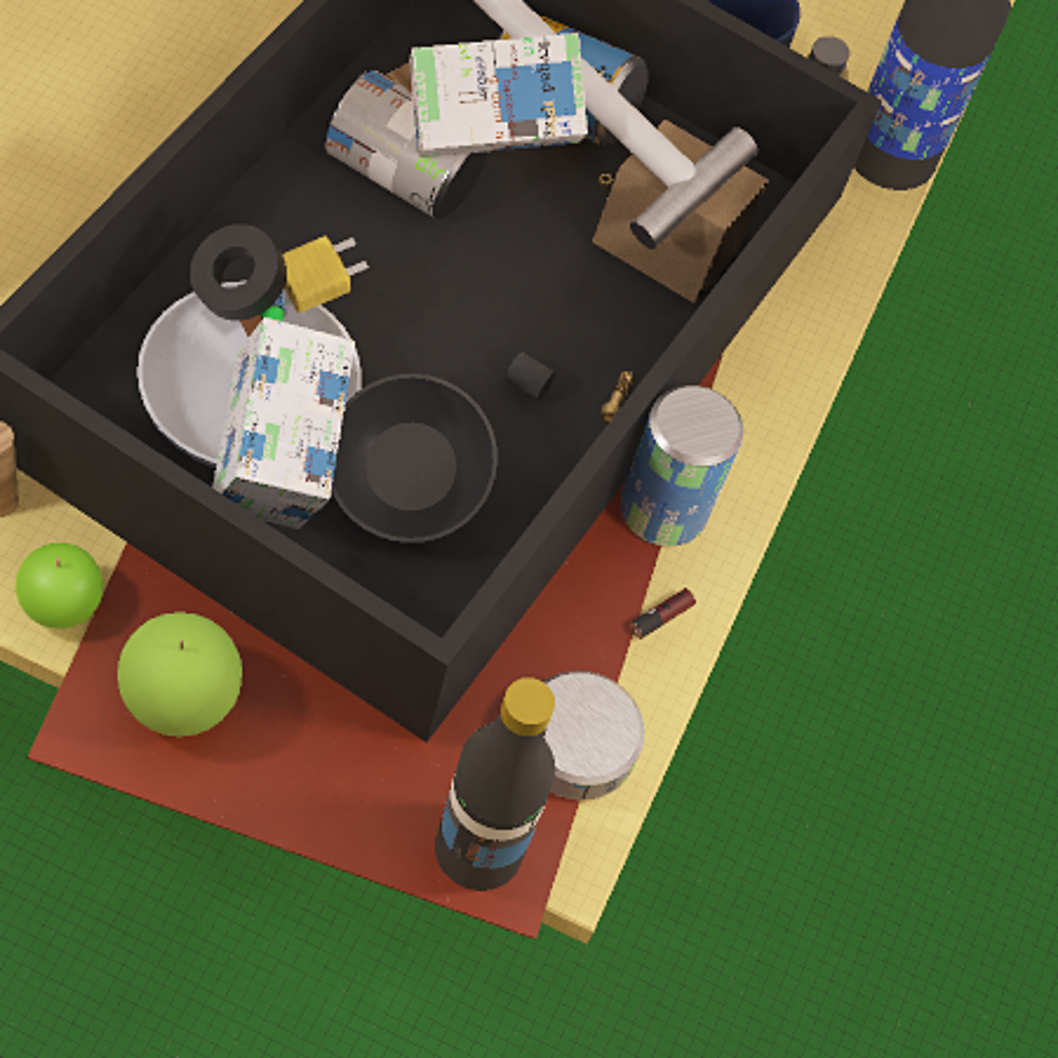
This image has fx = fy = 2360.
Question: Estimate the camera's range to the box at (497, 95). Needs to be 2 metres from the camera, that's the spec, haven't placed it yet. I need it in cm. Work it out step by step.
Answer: Actual size ≈ 12.2 cm
Edge pixels: (415, 103), (581, 87)
Apparent size = √((581 - 415)² + (103 - 87)²) = 167 px
Depth = focal length × actual size / apparent size = 2360 × 12.2 / 167 = 172.4 cm
